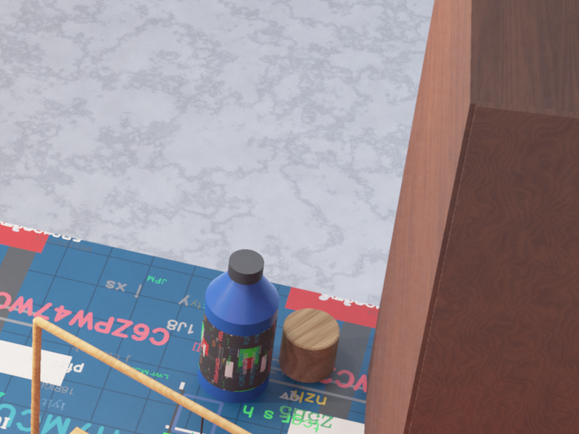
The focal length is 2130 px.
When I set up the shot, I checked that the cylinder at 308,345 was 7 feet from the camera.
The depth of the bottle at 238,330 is 6.8 feet.
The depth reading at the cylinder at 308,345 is 7 feet.
